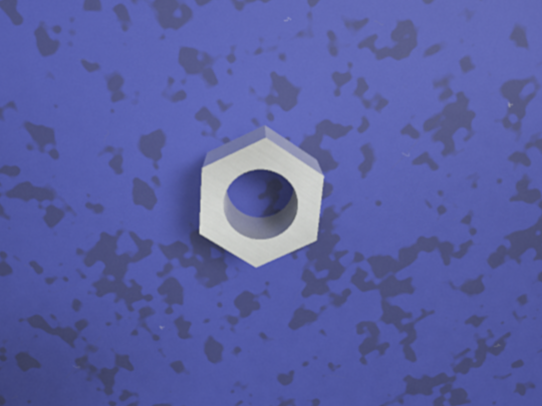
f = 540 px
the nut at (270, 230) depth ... 184 mm
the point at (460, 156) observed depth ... 191 mm
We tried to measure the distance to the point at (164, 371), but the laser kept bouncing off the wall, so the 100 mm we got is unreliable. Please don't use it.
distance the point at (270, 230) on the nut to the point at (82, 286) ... 77 mm
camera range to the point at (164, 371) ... 218 mm
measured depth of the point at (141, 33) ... 174 mm
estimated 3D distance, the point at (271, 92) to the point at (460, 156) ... 71 mm
